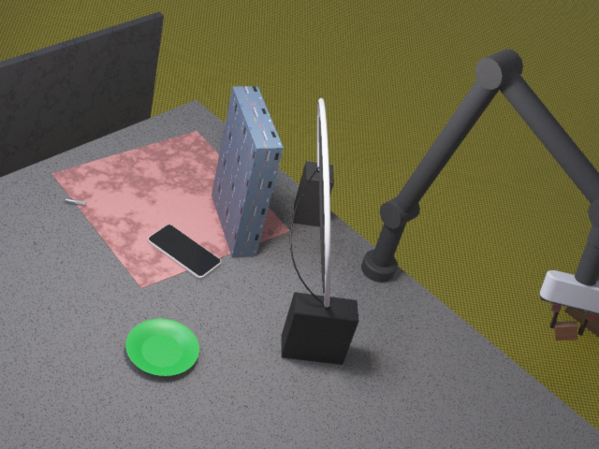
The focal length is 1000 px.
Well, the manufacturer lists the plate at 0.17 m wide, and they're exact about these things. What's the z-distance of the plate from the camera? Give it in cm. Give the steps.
Physical size = 17.0 cm (your figure)
Opposite edges: (126, 347), (198, 347)
Size in the image = 198 − 126 = 72 px
Depth = focal length × physical size ÷ size in the image = 1000 × 17.0 ÷ 72 = 236.1 cm
